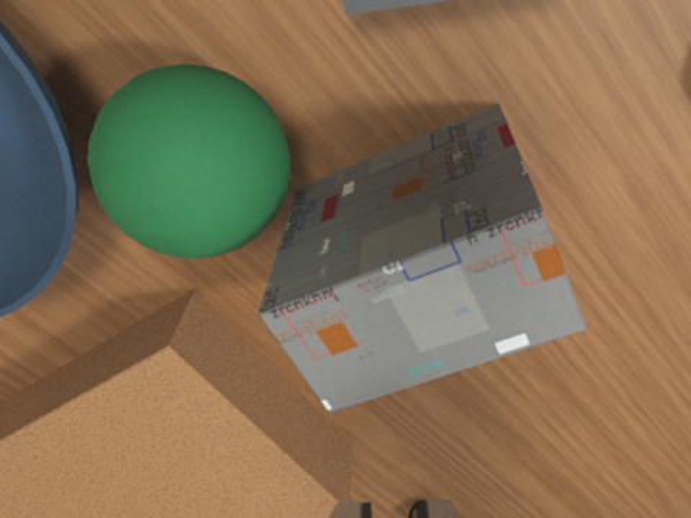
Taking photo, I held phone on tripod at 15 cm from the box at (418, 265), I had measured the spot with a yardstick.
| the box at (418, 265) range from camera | 15 cm |
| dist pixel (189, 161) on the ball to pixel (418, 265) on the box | 6 cm |
